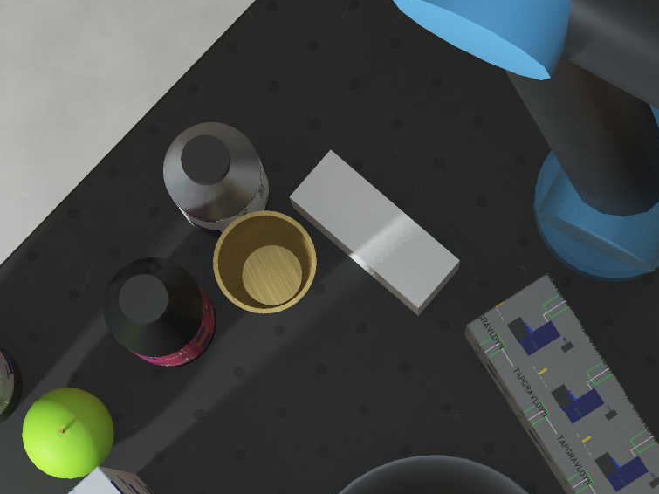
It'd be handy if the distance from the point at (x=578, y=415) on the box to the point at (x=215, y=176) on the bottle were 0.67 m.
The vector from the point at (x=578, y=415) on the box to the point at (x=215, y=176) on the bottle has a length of 0.28 m.
